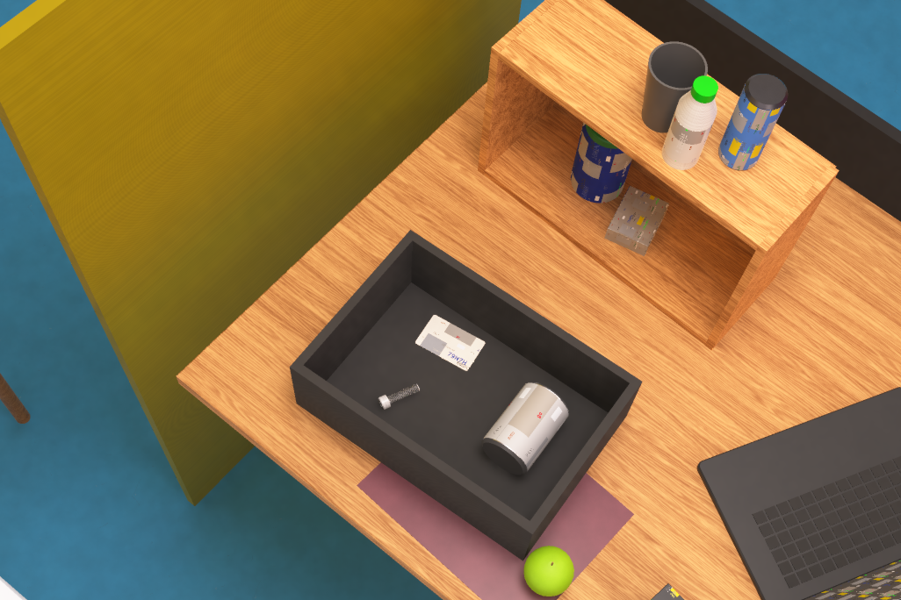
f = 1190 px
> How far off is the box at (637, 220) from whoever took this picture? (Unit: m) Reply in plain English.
Around 1.77 metres.
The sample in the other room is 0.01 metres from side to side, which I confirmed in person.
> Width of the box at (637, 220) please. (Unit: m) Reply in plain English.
Just about 0.07 metres.
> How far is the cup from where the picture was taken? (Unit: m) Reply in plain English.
Roughly 1.51 metres.
